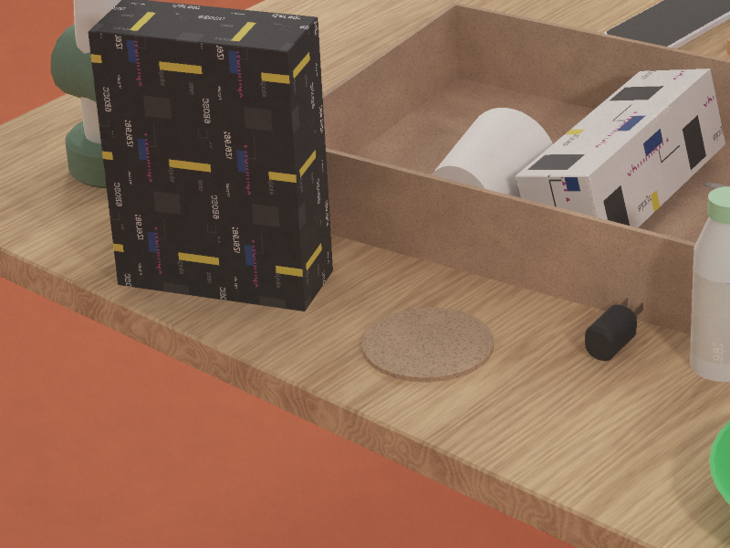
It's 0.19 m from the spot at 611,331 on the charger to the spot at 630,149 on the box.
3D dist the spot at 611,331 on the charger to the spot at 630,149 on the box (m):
0.19
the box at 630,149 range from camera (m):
1.68
